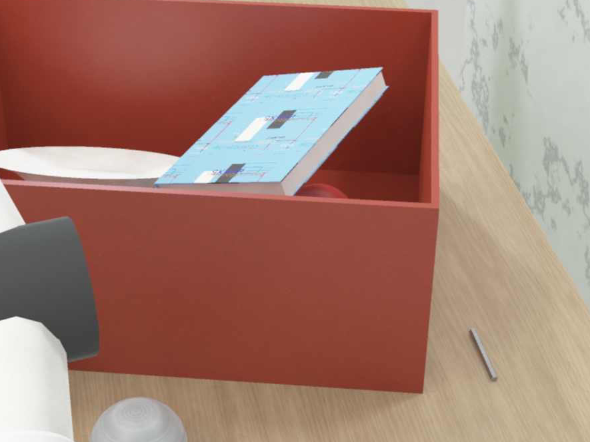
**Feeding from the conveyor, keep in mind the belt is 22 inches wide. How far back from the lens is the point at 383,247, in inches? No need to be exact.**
37 inches

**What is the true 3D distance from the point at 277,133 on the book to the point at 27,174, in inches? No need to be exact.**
8 inches

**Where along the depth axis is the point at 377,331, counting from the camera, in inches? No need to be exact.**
38 inches

